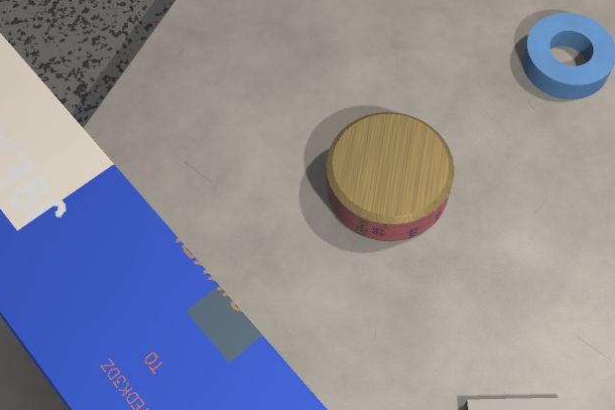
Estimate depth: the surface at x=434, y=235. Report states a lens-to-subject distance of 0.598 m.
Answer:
0.598 m
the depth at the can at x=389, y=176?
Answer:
around 0.579 m
